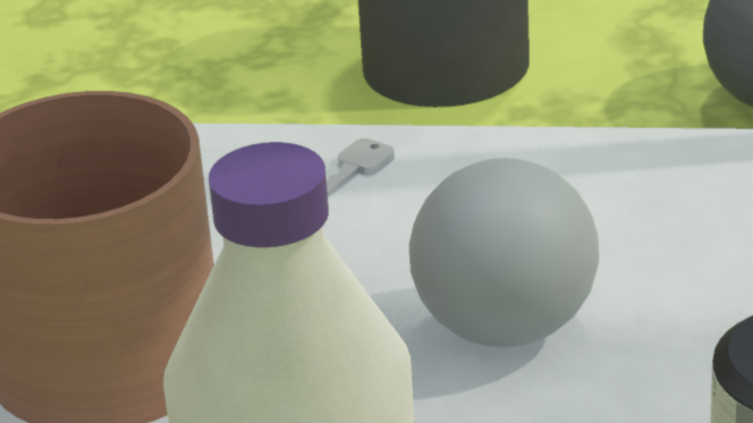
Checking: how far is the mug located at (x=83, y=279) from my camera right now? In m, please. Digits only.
0.825

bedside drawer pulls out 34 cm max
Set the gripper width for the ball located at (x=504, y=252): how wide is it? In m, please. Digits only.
0.065

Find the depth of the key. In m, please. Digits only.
0.981

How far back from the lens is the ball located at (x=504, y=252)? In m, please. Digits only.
0.832

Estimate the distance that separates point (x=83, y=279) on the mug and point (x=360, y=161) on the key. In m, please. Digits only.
0.197

